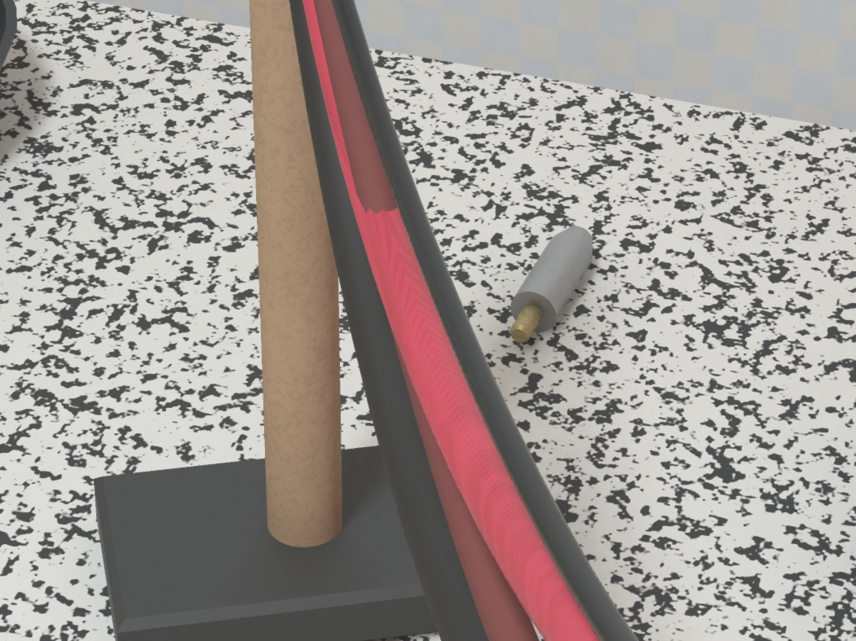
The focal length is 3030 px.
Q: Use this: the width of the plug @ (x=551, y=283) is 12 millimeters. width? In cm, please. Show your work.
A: Real span = 1.2 cm, as given
There's nothing to calculate: the width is 1.2 cm.
